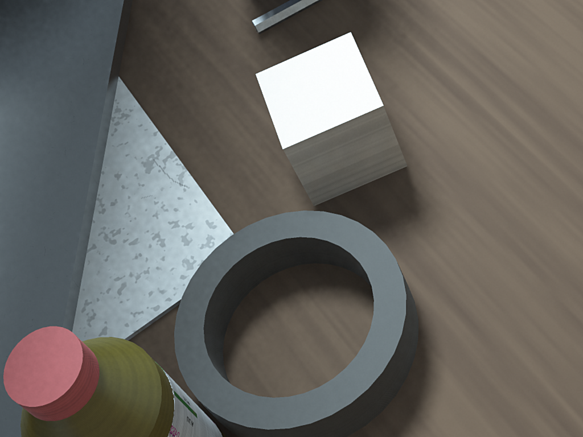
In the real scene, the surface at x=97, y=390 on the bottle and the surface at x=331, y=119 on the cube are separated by 17 cm, point to point.
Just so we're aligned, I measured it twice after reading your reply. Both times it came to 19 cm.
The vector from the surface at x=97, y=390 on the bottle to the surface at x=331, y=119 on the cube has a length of 19 cm.
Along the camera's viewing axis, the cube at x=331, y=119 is 56.2 cm out.
